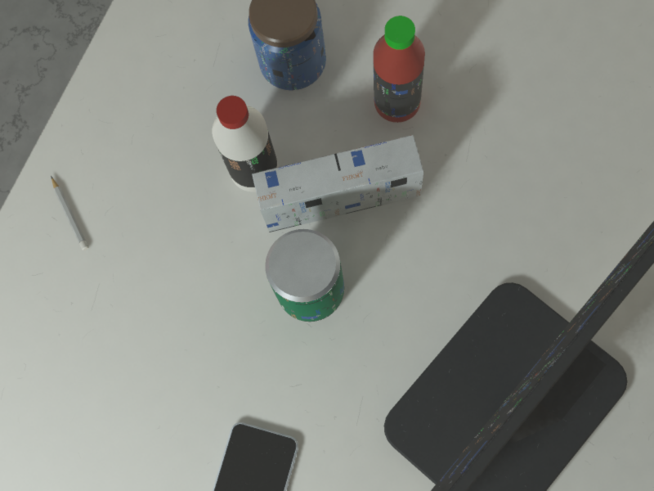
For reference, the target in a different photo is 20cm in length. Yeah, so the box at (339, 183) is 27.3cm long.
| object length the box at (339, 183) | 27.3cm |
